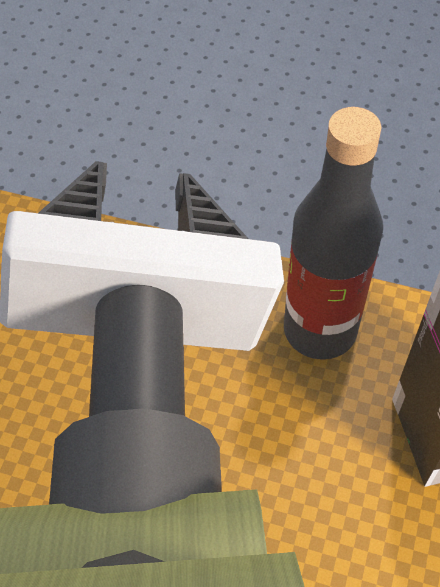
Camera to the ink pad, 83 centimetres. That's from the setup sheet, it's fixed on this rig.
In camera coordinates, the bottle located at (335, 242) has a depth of 53 centimetres.
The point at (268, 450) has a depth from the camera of 62 centimetres.
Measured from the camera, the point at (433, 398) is 55 centimetres away.
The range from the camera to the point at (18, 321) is 40 centimetres.
